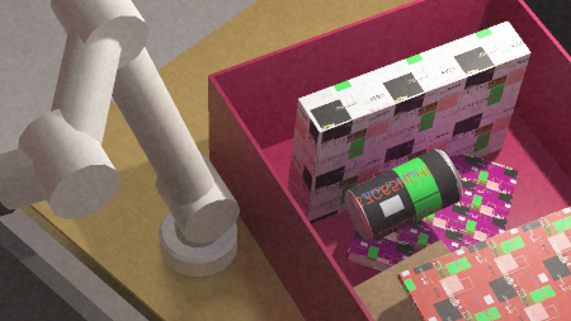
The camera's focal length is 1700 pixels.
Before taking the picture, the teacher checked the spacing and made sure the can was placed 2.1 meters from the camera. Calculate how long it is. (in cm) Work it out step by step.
Distance = 210.0 cm (your figure)
Edge pixels: (351, 219), (456, 170)
Apparent size = √((456 − 351)² + (219 − 170)²) = 116 px
Physical size = distance × apparent size ÷ focal length = 210.0 × 116 ÷ 1700 = 14.3 cm
